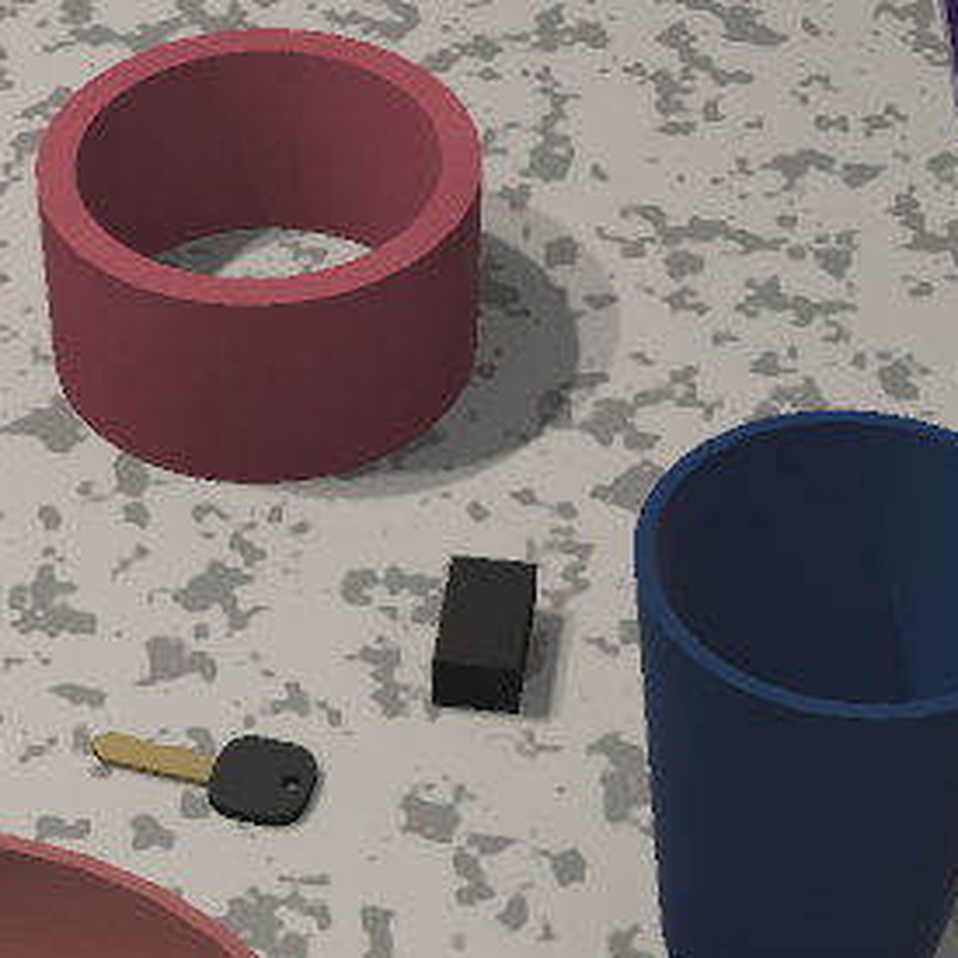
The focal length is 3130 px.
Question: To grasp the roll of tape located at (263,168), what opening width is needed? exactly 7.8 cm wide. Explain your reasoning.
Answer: True size ≈ 7.8 cm (given)
So the width is 7.8 cm.
